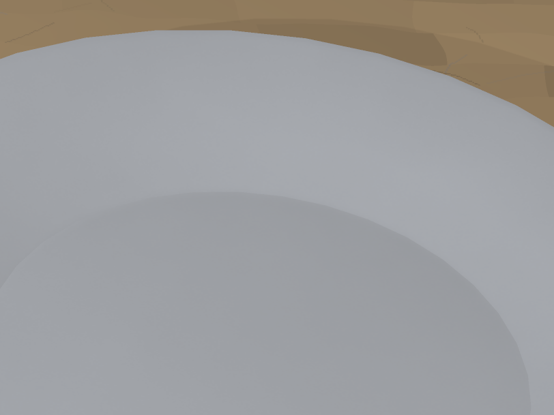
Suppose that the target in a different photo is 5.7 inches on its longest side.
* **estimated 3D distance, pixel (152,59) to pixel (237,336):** 4.2 inches
